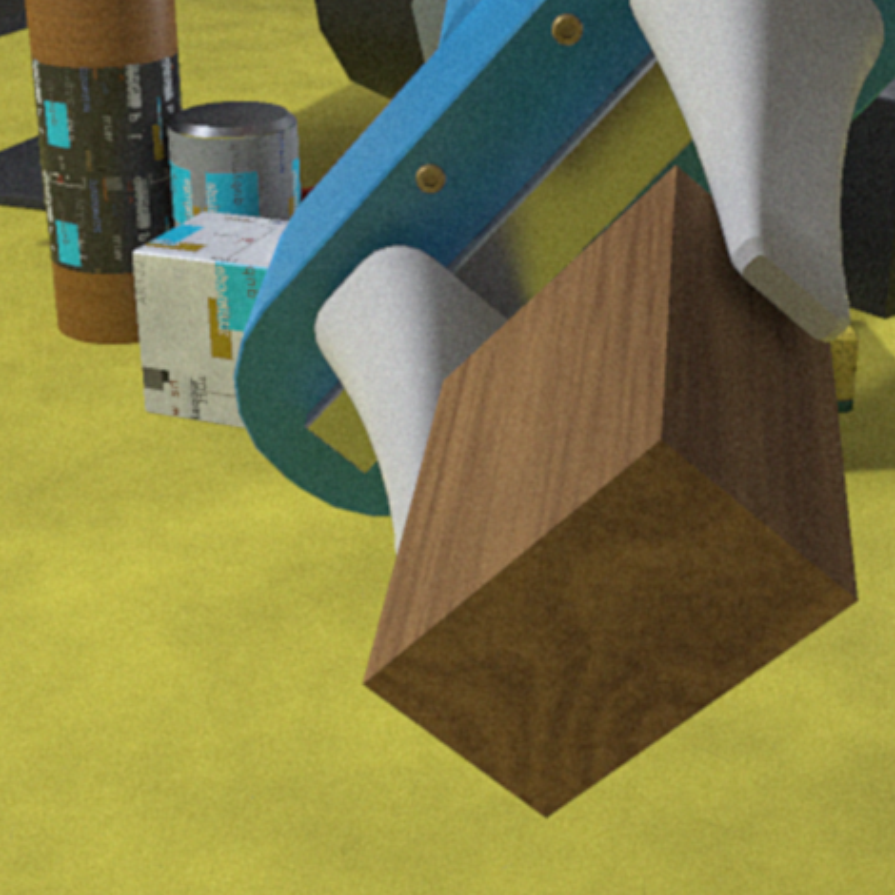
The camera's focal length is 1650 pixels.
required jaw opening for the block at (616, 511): 62 mm
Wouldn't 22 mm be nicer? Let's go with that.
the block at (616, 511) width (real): 62 mm
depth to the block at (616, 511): 152 mm
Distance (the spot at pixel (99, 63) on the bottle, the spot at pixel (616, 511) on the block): 714 mm
